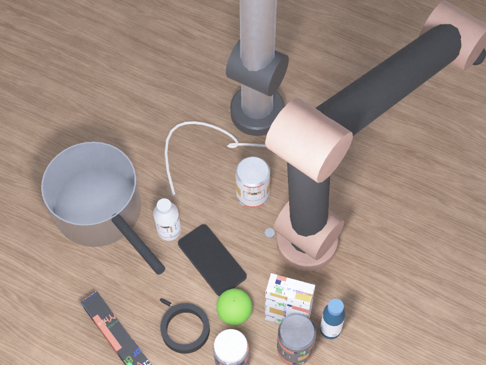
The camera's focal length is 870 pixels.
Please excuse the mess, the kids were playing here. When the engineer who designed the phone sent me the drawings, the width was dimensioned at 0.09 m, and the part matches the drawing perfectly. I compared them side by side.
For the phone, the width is 0.09 m.
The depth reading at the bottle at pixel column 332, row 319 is 2 m.
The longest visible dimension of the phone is 0.19 m.
